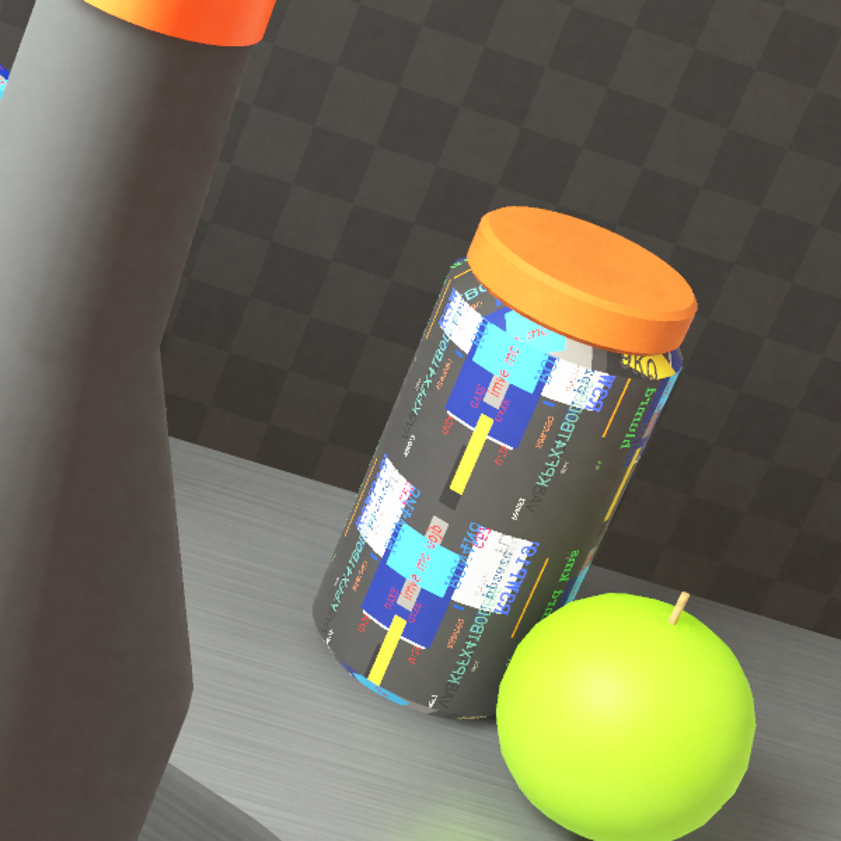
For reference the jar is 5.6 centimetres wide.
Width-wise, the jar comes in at 5.6 centimetres.
